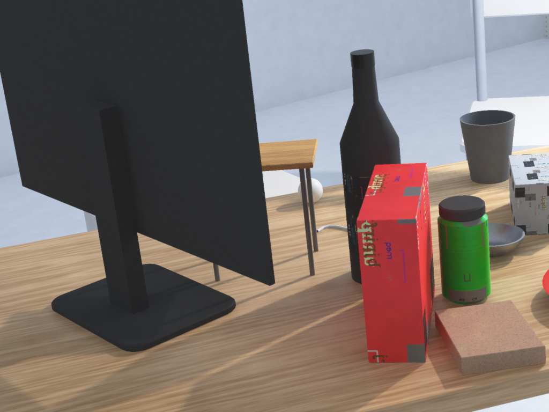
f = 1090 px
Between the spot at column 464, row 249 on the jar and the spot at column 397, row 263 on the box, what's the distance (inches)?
About 6.4 in
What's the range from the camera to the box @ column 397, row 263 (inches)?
About 46.6 in
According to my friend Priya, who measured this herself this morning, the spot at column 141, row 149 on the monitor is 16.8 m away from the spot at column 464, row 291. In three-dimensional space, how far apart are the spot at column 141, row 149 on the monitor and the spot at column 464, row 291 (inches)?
That 16.8 m doesn't fit this picture. I'd estimate 16.8 in.
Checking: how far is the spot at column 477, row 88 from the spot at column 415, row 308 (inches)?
About 72.7 in
